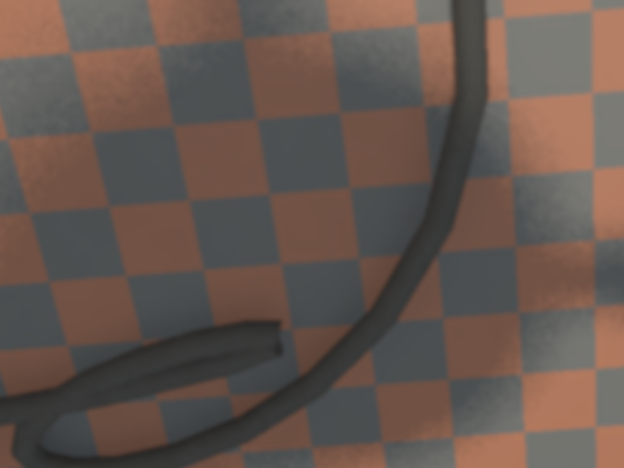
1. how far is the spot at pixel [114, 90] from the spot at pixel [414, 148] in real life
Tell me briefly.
Around 4.5 centimetres.
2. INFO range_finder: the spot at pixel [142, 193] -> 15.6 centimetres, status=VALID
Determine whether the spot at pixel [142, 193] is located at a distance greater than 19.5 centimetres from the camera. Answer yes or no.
no
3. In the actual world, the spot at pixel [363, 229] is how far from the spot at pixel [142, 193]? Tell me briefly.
3.2 centimetres
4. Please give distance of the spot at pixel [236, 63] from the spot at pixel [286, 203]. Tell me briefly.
2.2 centimetres
